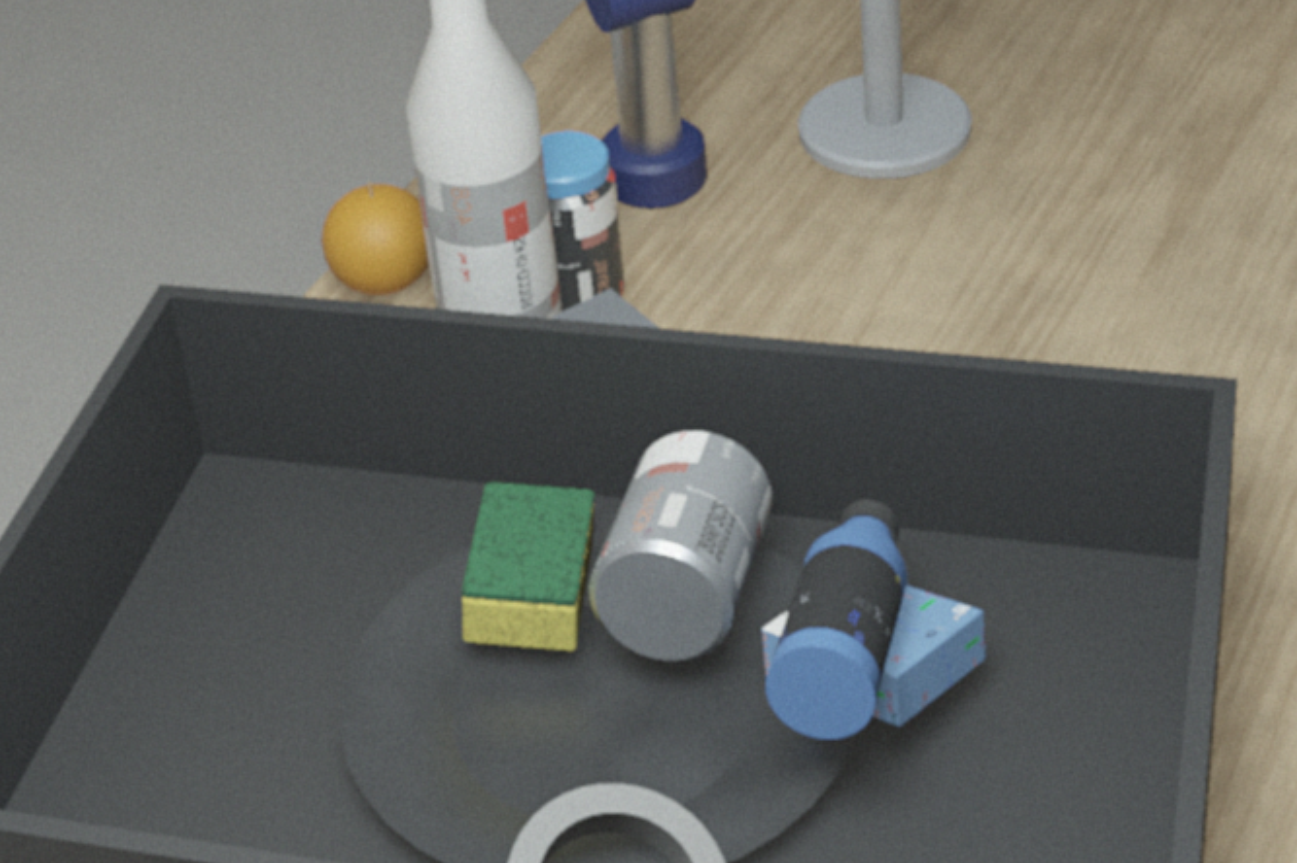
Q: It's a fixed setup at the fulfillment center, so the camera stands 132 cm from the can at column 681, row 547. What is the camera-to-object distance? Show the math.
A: Distance from the camera = 132.0 cm, as given
Answer: 132.0 cm
